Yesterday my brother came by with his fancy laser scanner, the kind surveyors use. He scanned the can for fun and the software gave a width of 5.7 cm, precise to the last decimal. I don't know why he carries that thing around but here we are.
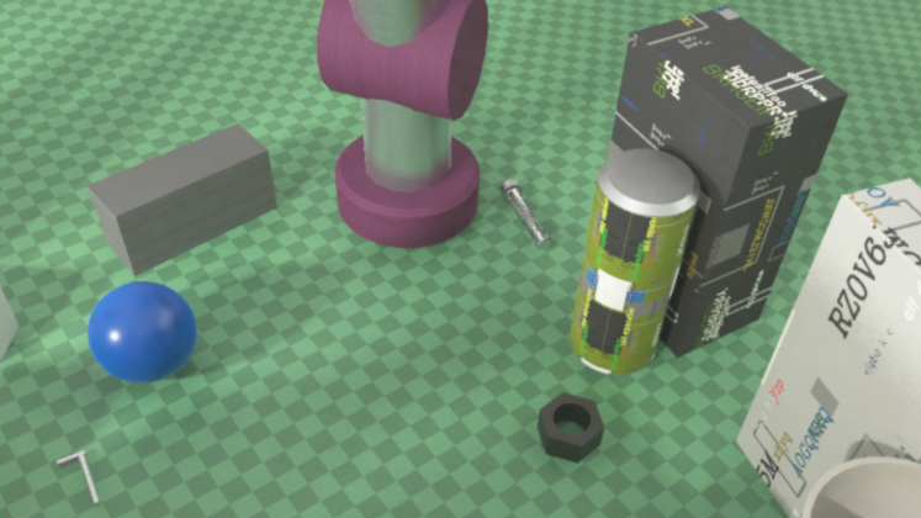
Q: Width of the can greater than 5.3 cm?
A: yes
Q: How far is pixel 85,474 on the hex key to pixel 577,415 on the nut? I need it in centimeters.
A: 29.5 cm
